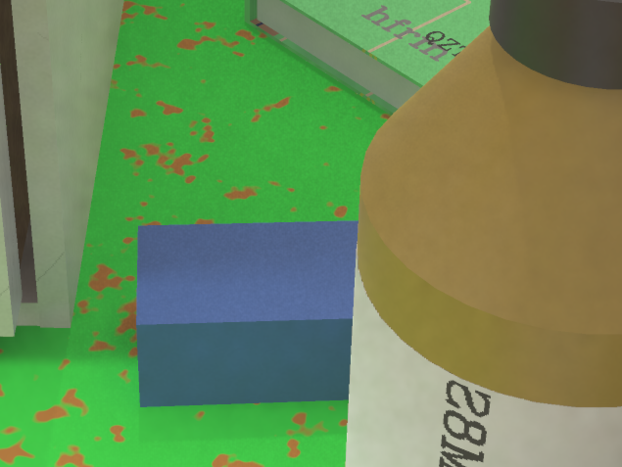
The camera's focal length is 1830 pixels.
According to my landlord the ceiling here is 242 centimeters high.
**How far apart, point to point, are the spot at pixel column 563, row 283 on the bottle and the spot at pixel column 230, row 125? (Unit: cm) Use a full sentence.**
The vector from the spot at pixel column 563, row 283 on the bottle to the spot at pixel column 230, row 125 has a length of 20 centimeters.

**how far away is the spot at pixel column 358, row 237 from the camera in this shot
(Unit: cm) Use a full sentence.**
Measured from the camera, the spot at pixel column 358, row 237 is 26.4 centimeters away.

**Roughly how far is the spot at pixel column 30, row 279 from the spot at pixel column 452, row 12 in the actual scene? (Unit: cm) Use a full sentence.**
The Euclidean distance from the spot at pixel column 30, row 279 to the spot at pixel column 452, row 12 measures 13 centimeters.

